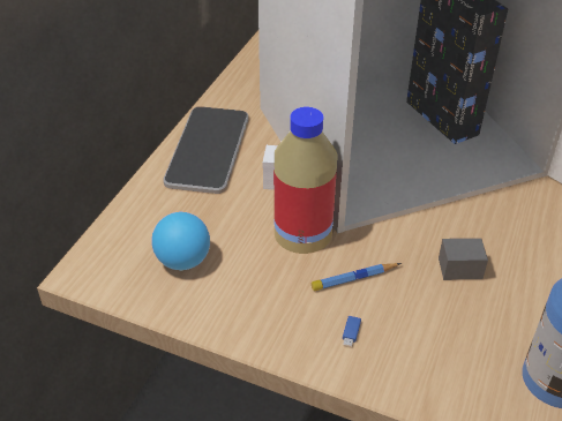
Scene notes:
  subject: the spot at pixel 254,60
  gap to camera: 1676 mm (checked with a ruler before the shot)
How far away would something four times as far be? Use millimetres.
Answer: 6704
